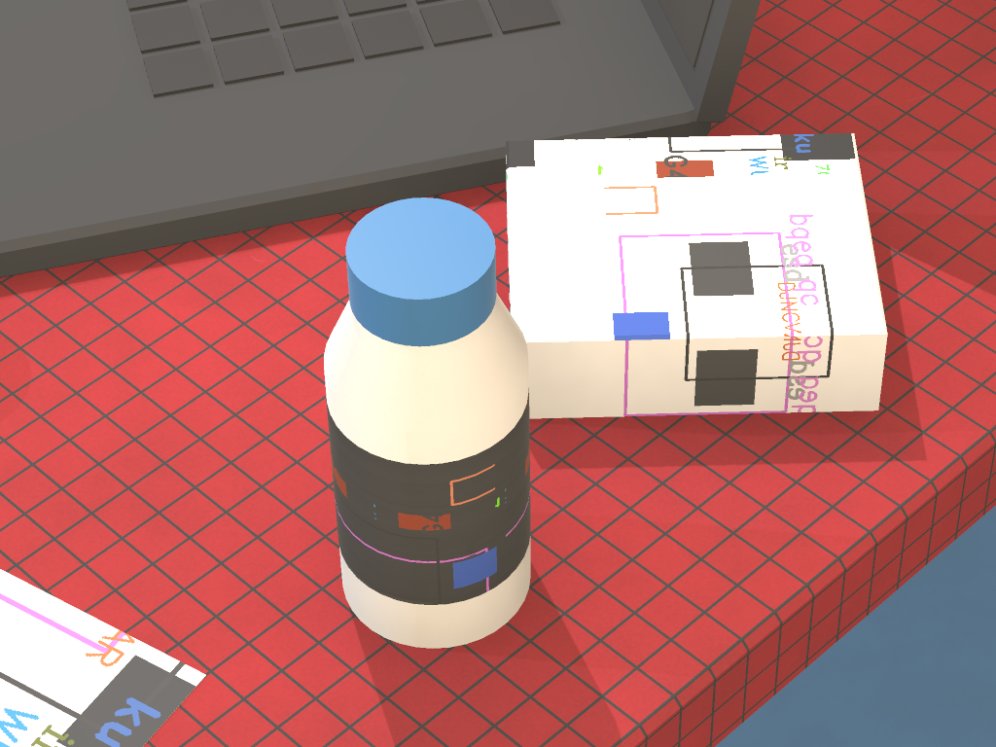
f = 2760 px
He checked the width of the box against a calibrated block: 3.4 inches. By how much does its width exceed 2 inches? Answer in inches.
1.4 inches
